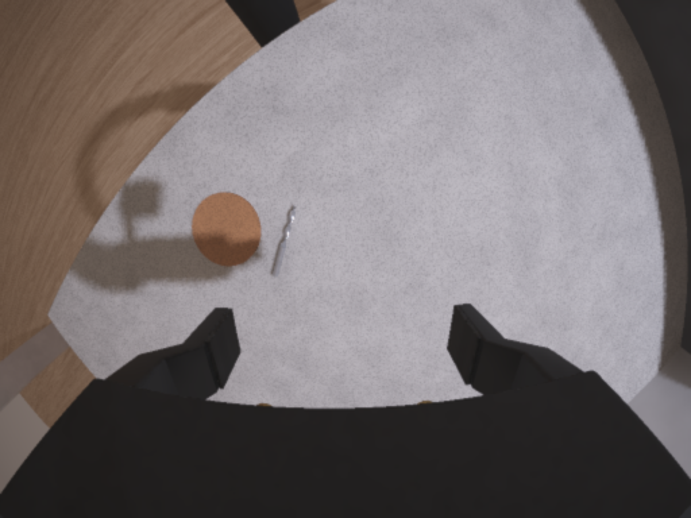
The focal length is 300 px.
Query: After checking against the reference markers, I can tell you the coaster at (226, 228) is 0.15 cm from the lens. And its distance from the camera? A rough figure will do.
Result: It looks closer to 33 cm, so I'd double-check that 0.15 cm.
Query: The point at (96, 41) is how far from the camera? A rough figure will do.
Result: ~87 cm
